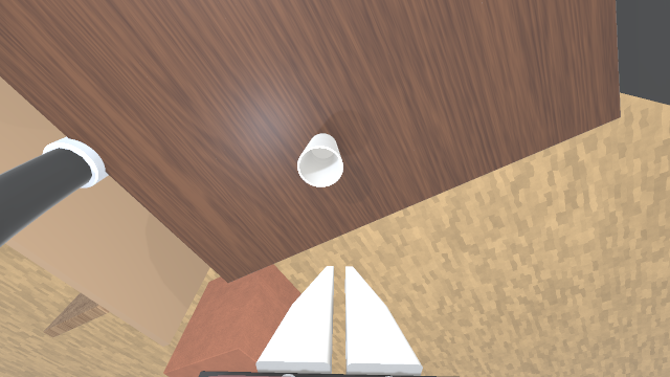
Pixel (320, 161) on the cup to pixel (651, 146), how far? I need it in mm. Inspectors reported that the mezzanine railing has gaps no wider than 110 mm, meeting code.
1923 mm
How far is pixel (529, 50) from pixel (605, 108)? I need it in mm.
171 mm
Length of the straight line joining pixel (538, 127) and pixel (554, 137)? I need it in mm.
38 mm
